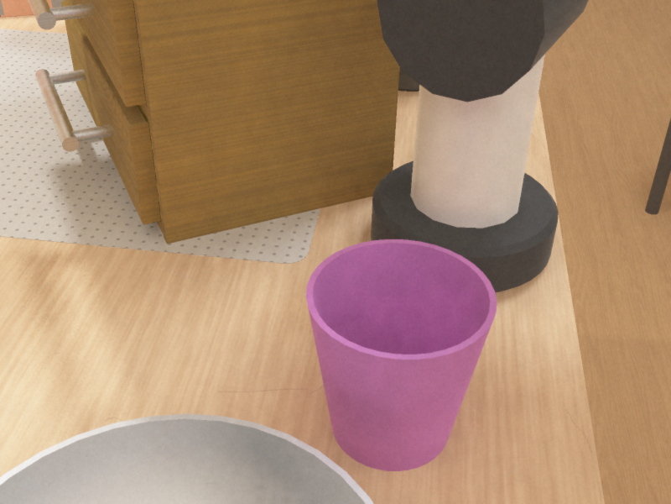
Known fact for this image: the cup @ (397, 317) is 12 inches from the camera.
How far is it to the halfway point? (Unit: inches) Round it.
6 inches

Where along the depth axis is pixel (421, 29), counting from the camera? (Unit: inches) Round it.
12 inches

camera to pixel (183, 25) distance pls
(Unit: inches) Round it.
13 inches

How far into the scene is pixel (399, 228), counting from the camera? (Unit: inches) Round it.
14 inches

